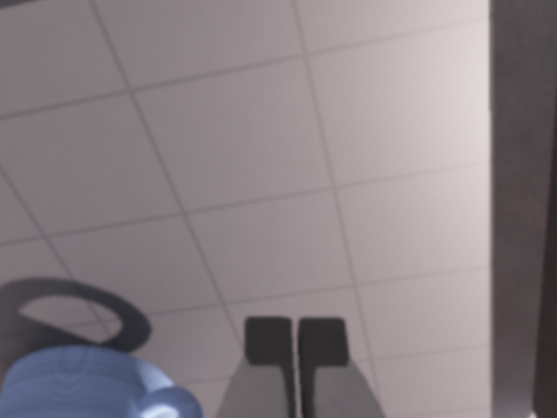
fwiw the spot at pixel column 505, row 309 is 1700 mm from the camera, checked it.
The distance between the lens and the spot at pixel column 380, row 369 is 314 mm.
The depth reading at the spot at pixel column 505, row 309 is 1700 mm.
